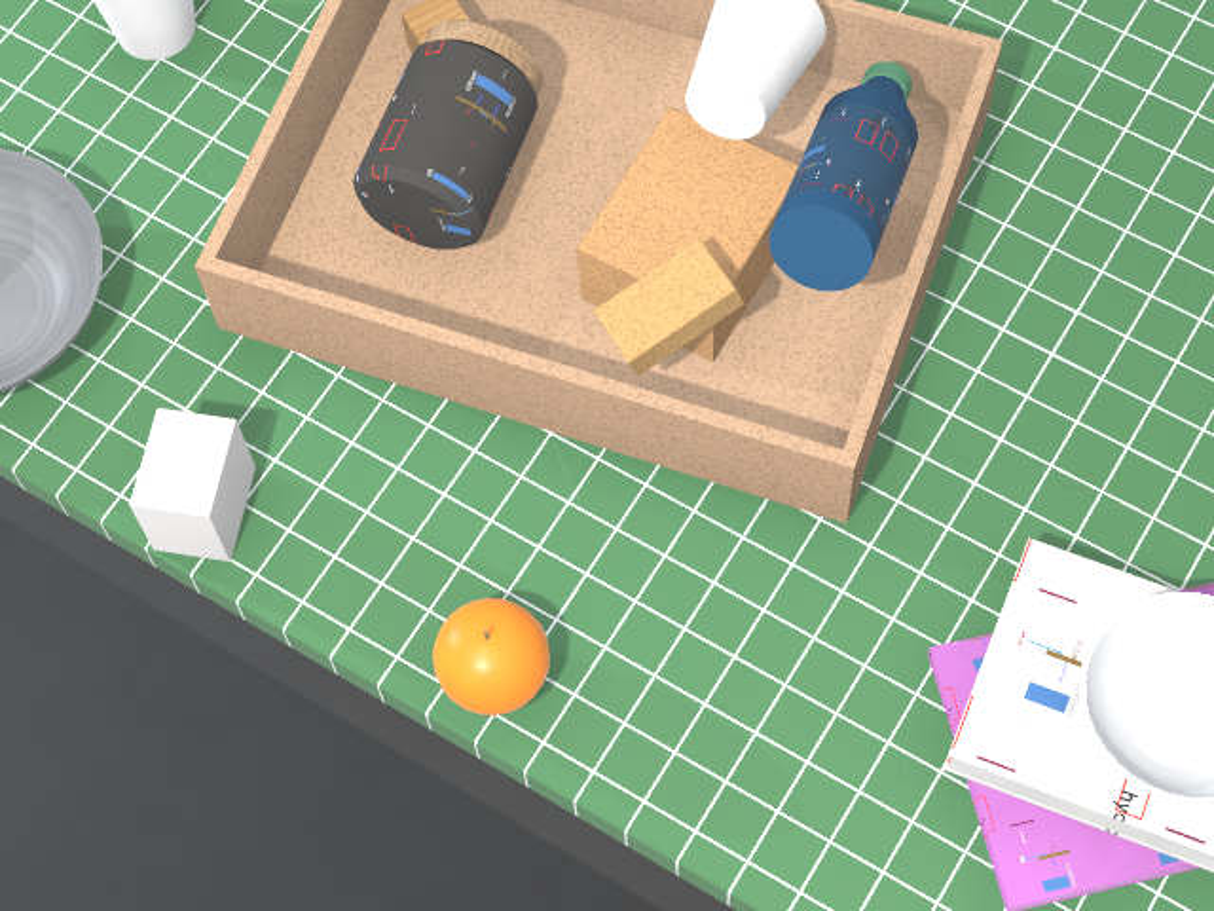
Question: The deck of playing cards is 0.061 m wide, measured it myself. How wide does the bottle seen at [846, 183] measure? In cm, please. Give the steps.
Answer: Depth ≈ 132.4 cm
Endpoints: (803, 155), (898, 193)
Size in pixels = √((898 − 803)² + (193 − 155)²) = 102 px
Focal length ≈ 2320 px
True size = depth × size in pixels ÷ focal length = 132.4 × 102 ÷ 2320 = 5.8 cm
